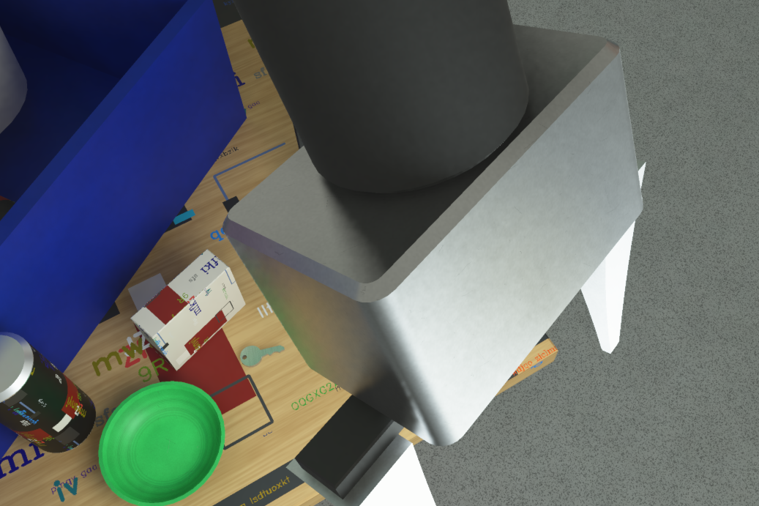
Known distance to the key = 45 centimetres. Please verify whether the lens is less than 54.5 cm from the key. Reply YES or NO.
YES
